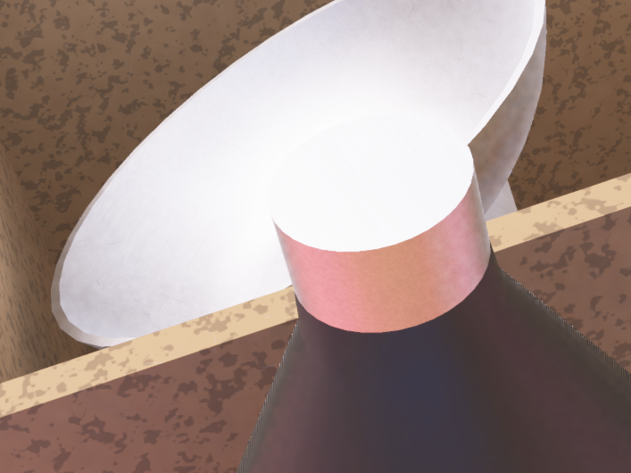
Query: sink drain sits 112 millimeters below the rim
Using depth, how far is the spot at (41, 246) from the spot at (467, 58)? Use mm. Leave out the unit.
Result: 187
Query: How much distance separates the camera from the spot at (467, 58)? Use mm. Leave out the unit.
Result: 542
